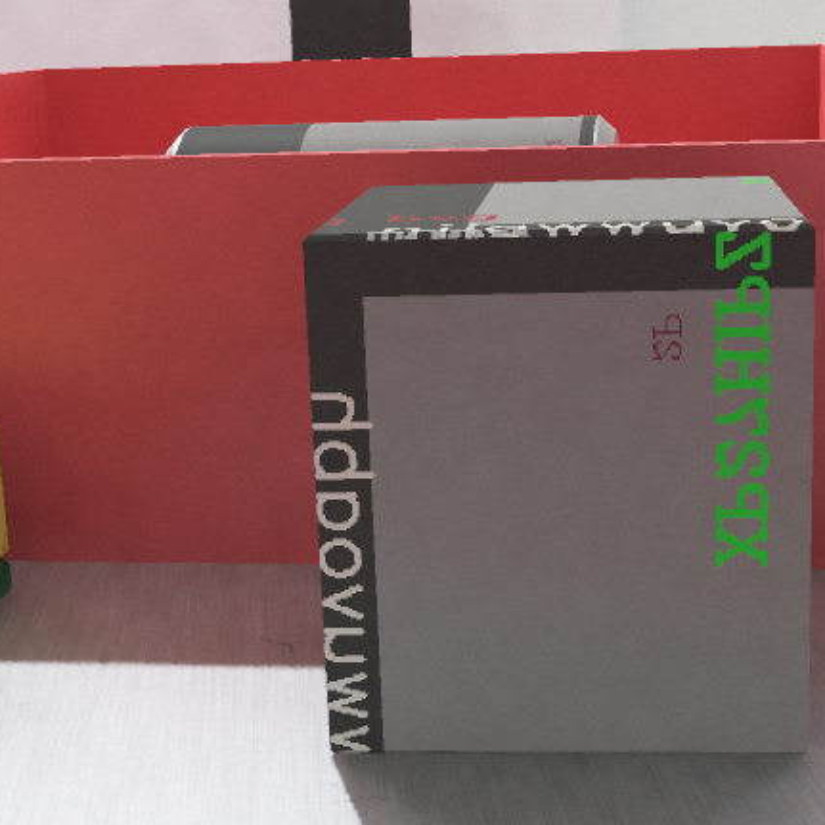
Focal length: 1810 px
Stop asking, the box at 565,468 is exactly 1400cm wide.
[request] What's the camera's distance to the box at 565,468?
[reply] 23.6cm.
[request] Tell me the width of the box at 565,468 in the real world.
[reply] I think there's been a mix-up: it looks like 6.4cm, not 1400cm.
